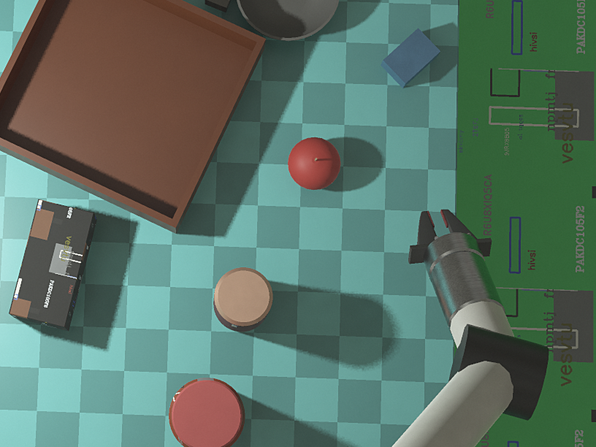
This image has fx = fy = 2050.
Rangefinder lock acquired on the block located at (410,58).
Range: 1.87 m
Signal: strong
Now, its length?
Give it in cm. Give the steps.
Distance from the camera = 187.0 cm (given)
Opposite edges: (391, 75), (429, 40)
Apparent size = sqrt((429 - 391)**2 + (75 - 40)**2) = 52 px
Physical size = distance from the camera * apparent size / focal length = 187.0 * 52 / 2050 = 4.7 cm
